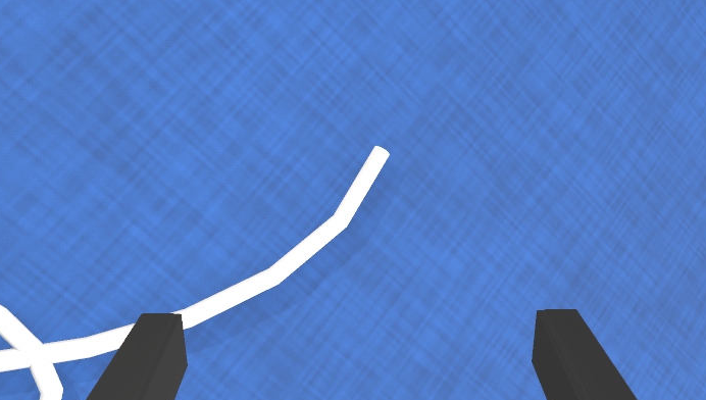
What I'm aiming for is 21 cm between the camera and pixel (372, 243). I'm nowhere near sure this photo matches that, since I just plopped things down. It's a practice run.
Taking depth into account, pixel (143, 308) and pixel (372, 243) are 8 cm apart.
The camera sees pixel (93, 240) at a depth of 21 cm.
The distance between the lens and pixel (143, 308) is 22 cm.
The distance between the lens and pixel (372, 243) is 25 cm.
